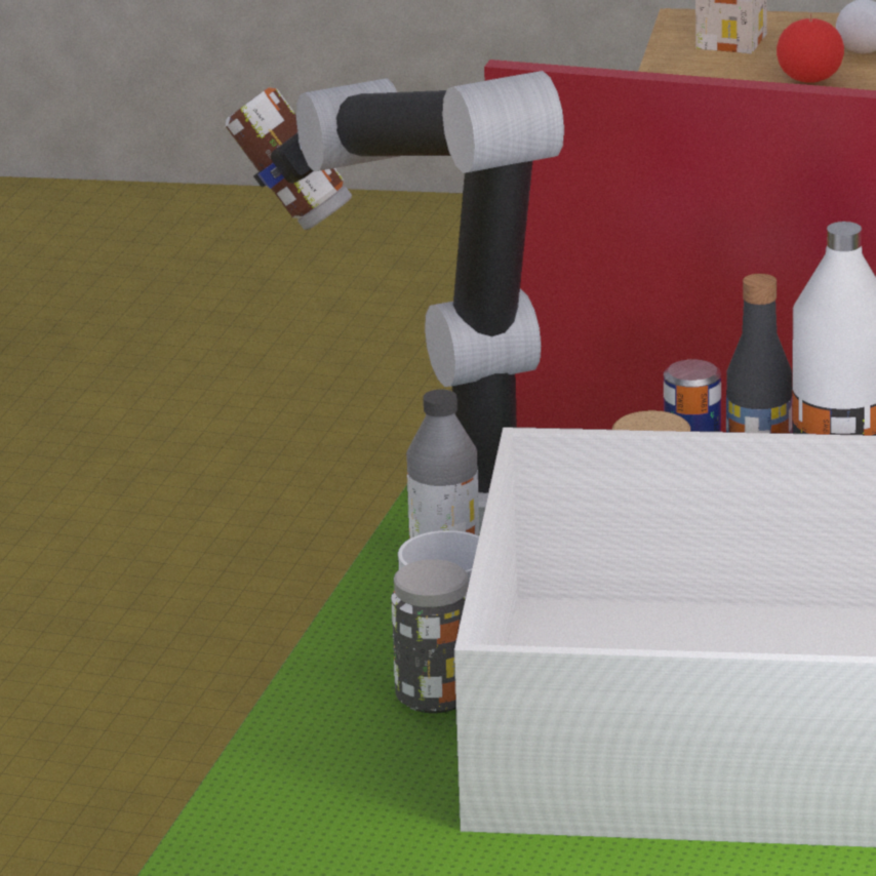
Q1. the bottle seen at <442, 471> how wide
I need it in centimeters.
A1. approx. 6cm

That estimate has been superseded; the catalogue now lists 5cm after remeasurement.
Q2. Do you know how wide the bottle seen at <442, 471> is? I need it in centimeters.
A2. 5cm

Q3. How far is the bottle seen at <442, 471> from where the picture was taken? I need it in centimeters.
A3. approx. 300cm

